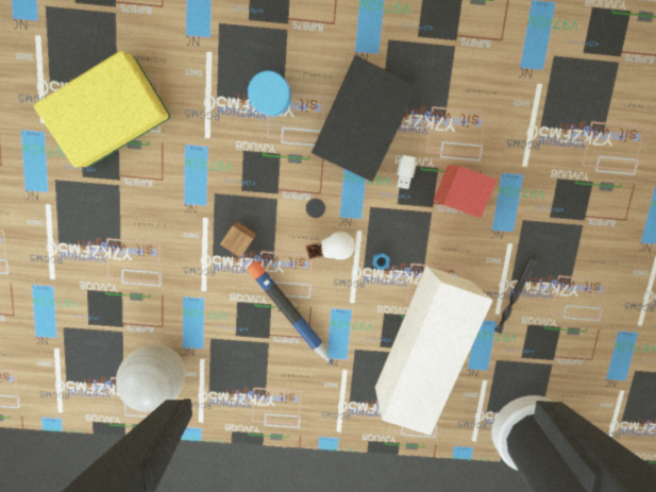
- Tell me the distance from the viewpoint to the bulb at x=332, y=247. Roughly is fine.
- In camera coordinates, the bulb at x=332, y=247 has a depth of 41 cm.
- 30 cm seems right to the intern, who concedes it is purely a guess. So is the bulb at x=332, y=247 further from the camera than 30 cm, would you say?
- Yes
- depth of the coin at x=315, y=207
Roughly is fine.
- The camera is separated from the coin at x=315, y=207 by 43 cm.
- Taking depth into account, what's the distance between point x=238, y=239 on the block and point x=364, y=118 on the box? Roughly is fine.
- A string stretched from point x=238, y=239 on the block to point x=364, y=118 on the box would measure 17 cm.
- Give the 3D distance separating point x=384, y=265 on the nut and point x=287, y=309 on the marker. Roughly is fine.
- The direct distance between point x=384, y=265 on the nut and point x=287, y=309 on the marker works out to 11 cm.
